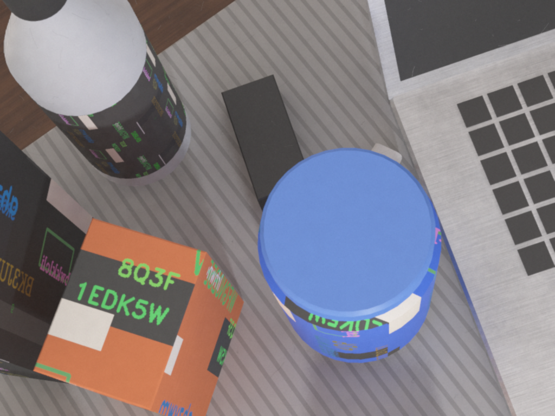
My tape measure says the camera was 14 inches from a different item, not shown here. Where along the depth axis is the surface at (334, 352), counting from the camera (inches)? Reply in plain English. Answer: The camera is 20.1 inches from the surface at (334, 352).
